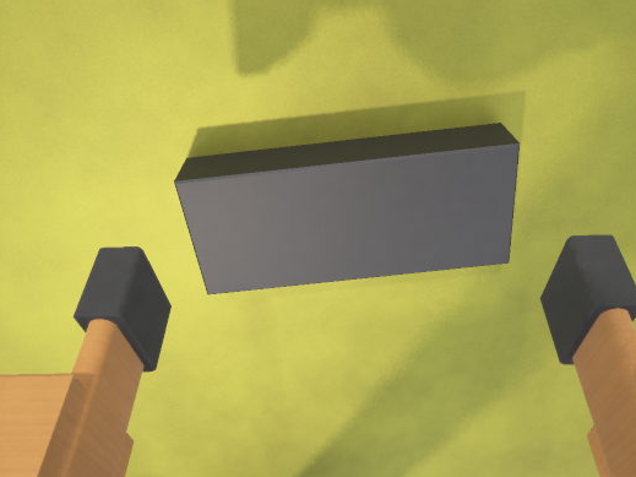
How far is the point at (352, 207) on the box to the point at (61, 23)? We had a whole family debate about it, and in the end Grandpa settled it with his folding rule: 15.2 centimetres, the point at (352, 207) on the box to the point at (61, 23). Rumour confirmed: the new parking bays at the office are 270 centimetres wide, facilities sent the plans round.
It's 15.2 centimetres, as stated.
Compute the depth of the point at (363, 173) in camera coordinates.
The camera is 23.7 centimetres from the point at (363, 173).
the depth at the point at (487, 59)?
It's 24 centimetres away.
